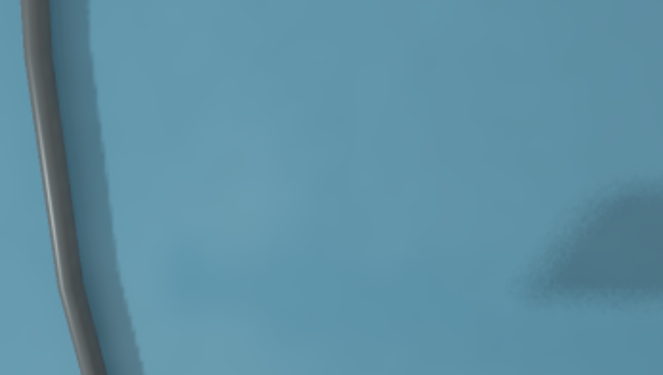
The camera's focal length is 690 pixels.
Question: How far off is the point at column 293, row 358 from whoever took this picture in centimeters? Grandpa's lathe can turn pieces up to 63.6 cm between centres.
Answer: 17.4

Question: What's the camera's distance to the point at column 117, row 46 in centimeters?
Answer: 16

